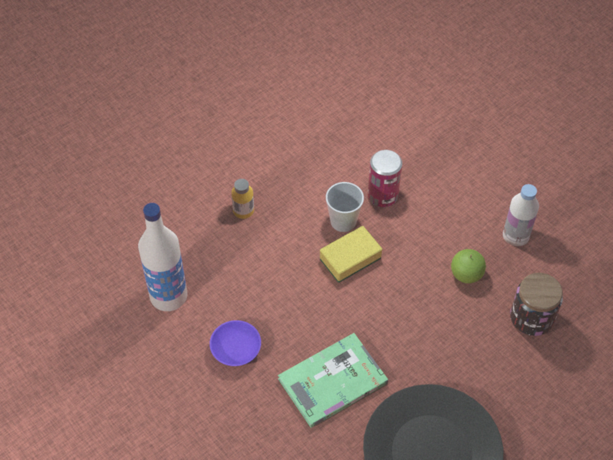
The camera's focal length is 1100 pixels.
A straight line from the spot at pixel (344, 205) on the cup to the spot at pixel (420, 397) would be 0.46 metres long.
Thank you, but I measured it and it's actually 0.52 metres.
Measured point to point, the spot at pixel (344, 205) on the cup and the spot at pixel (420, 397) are 0.52 metres apart.
